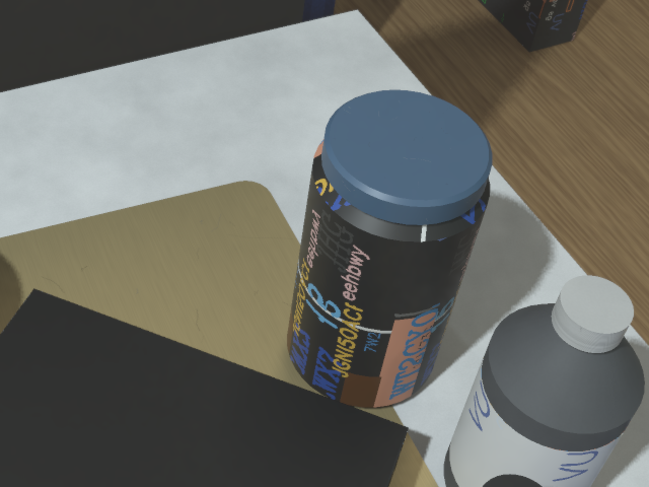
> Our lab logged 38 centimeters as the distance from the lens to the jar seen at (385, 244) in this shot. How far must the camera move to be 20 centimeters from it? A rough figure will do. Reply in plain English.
Going by the figure you gave, it's 18 centimeters.
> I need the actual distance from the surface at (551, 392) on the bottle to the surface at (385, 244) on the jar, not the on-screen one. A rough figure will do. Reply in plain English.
The surface at (551, 392) on the bottle and the surface at (385, 244) on the jar are 8 centimeters apart.
